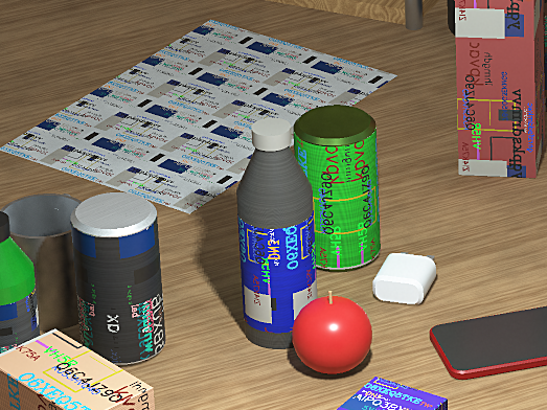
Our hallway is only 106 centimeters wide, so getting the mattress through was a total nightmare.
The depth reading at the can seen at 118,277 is 285 centimeters.
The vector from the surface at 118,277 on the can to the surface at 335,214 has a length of 21 centimeters.
